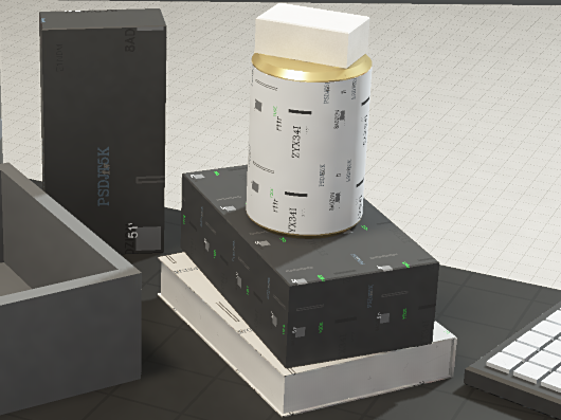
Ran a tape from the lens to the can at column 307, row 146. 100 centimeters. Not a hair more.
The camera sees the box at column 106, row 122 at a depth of 115.8 centimeters.
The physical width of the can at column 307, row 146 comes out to 6.8 centimeters.
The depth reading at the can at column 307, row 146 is 100 centimeters.
